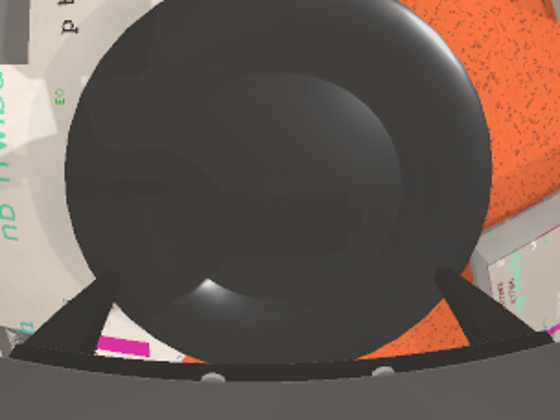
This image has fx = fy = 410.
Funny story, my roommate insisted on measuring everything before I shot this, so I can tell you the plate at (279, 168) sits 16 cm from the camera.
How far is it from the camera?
16 cm
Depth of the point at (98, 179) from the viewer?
15.1 cm
